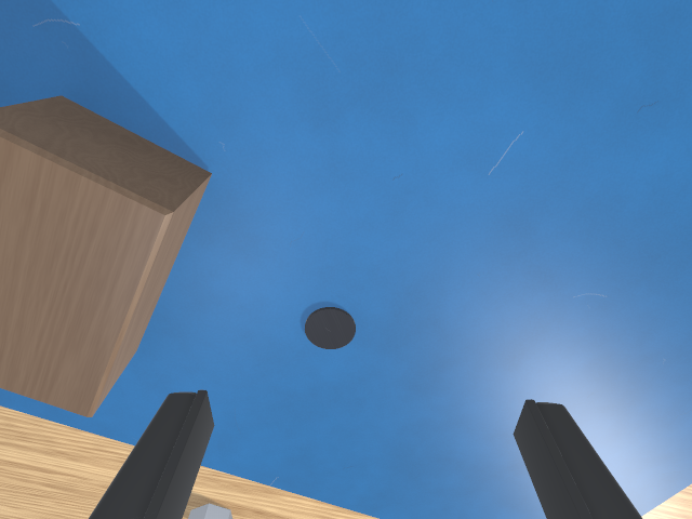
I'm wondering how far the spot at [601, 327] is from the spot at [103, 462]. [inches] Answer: 11.1 in
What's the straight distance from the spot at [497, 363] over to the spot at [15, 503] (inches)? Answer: 12.2 in
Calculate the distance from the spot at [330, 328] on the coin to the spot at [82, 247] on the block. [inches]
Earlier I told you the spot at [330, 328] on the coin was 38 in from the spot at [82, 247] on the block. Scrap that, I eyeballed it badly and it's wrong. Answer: 4 in
